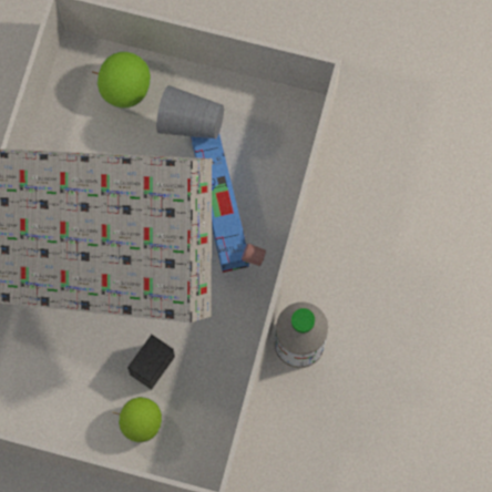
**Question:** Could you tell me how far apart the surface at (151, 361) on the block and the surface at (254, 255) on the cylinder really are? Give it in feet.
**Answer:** 0.6 ft

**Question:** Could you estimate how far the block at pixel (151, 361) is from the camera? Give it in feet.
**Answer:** 6.9 ft

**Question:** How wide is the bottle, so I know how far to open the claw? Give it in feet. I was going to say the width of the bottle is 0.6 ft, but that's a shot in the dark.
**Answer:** 0.2 ft

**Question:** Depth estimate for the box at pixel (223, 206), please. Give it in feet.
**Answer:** 7.1 ft

